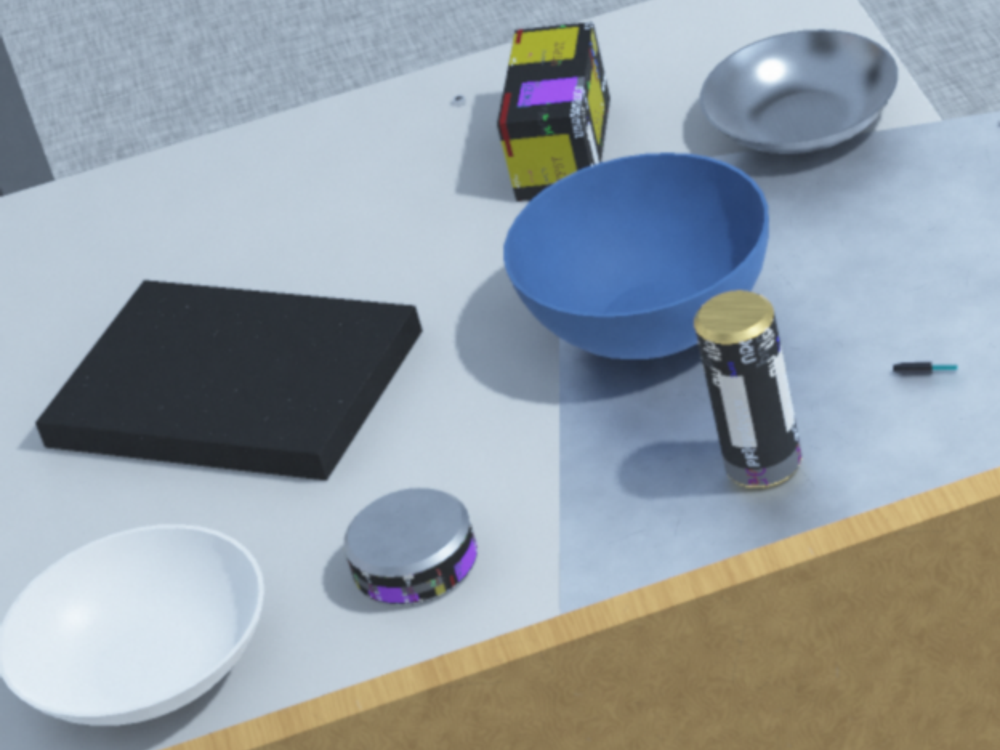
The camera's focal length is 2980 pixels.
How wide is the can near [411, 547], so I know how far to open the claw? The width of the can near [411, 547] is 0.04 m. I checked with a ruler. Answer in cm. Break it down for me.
Real span ≈ 4.0 cm (given)
Answer: 4.0 cm
